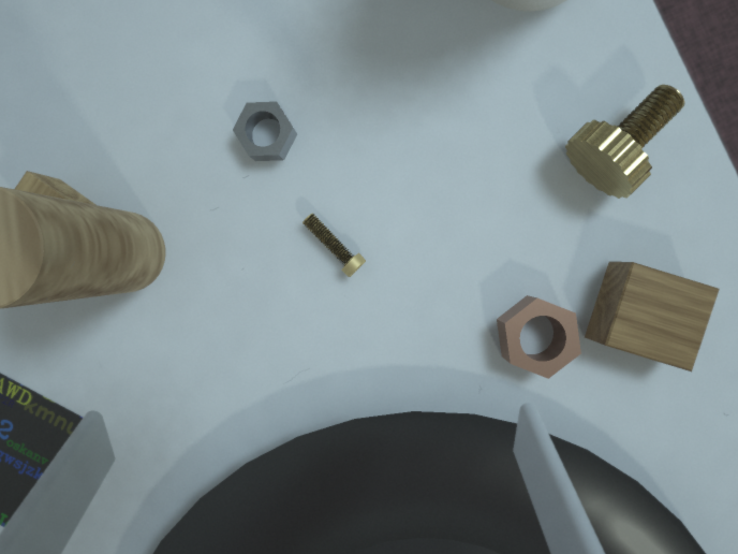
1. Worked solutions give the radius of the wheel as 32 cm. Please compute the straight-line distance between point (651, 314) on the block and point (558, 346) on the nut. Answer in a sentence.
The direct distance between point (651, 314) on the block and point (558, 346) on the nut works out to 3.3 cm.
